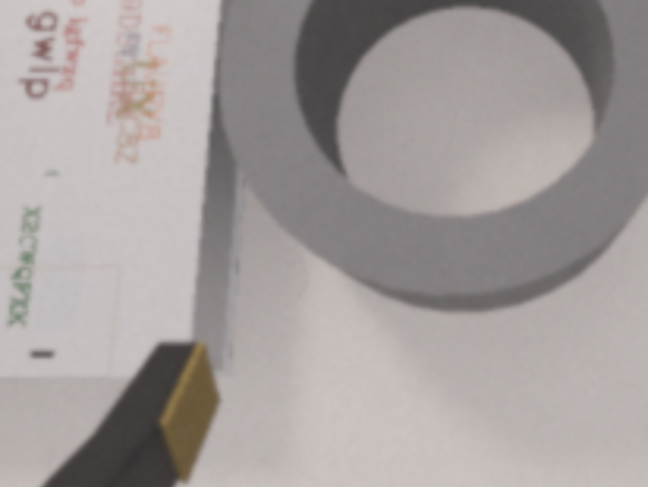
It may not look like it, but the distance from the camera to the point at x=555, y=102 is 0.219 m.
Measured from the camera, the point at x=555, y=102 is 0.219 m away.
